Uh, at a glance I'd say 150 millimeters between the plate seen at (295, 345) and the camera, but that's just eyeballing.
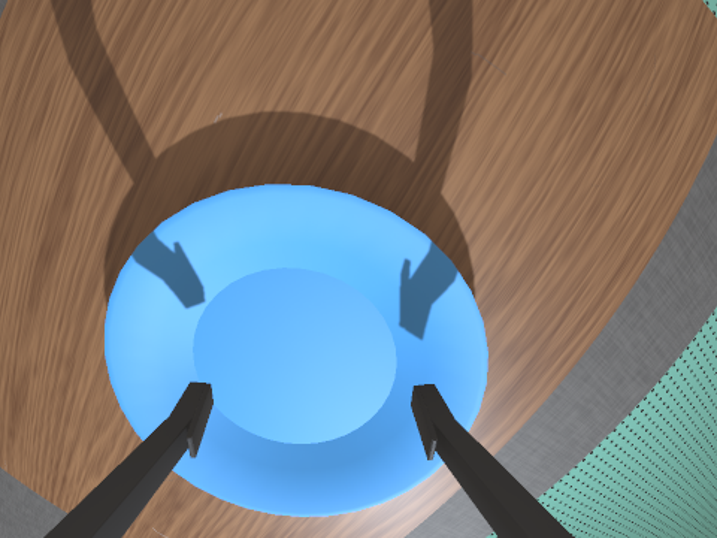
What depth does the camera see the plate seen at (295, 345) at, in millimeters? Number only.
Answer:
172
